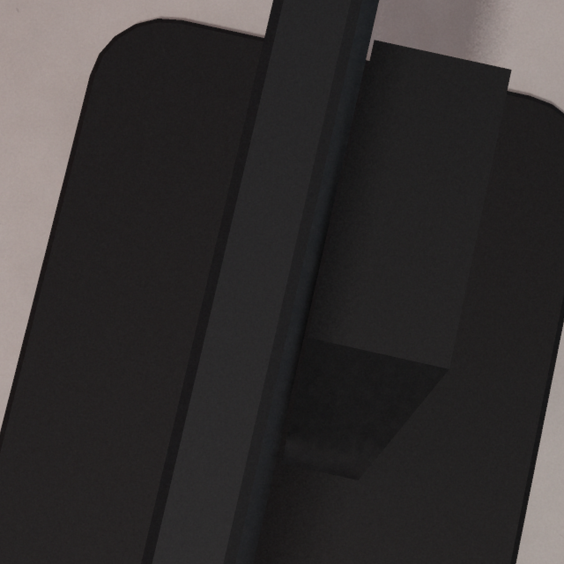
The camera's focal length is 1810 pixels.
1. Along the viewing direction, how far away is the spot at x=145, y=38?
Roughly 0.604 m from the viewpoint.
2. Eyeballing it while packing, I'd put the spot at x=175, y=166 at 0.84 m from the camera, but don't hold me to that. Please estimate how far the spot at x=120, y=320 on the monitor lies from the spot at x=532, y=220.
Roughly 0.139 m.
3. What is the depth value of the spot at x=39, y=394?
Roughly 0.582 m from the viewpoint.
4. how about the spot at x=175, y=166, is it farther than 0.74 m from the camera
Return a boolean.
False
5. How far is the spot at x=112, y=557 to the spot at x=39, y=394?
The distance is about 0.057 m.
